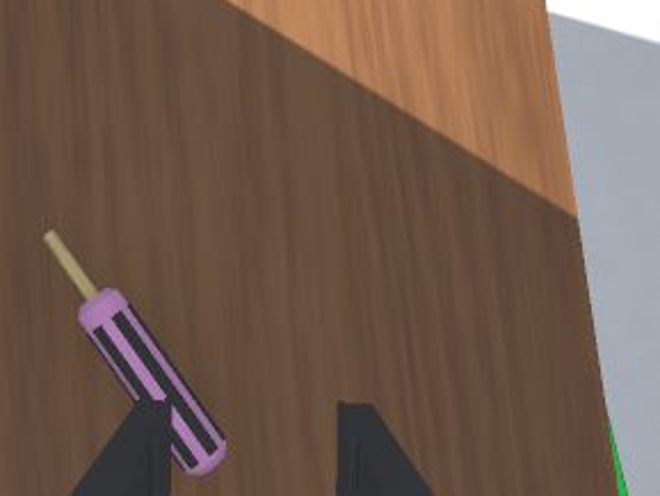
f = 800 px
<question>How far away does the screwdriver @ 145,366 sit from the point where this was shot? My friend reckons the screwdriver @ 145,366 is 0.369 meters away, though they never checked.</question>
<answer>The camera is 0.295 meters from the screwdriver @ 145,366.</answer>
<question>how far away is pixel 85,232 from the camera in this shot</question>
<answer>Somewhere near 0.31 meters.</answer>
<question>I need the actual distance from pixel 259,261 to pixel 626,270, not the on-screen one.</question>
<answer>Around 1.212 meters.</answer>
